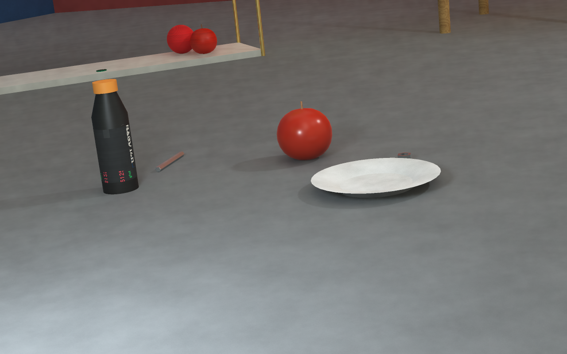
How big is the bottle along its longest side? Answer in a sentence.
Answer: The true length of the bottle, not its pixel size, is 143 mm.
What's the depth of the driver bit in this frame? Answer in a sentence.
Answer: In camera coordinates, the driver bit has a depth of 1274 mm.
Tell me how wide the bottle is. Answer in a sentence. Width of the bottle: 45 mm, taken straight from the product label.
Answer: The physical width of the bottle comes out to 45 mm.
